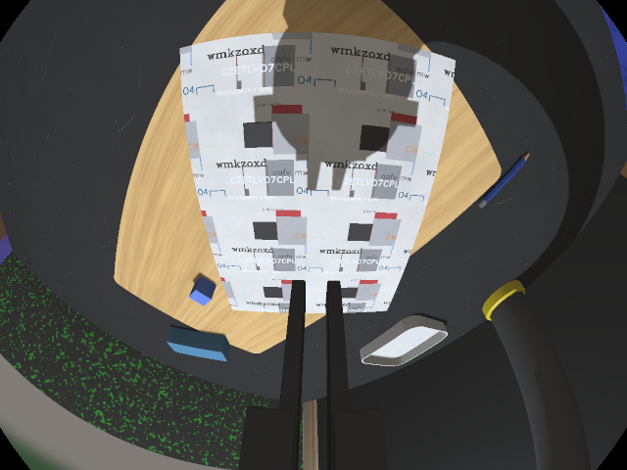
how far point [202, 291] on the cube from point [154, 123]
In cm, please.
18.1 cm
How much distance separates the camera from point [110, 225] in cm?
20 cm
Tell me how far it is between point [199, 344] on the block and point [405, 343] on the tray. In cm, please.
35 cm
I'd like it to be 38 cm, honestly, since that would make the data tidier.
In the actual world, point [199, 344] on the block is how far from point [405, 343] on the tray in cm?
35 cm
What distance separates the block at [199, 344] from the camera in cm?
30.7 cm
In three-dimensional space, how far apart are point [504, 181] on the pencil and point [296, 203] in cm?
21.1 cm
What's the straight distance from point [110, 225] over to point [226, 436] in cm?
59.4 cm
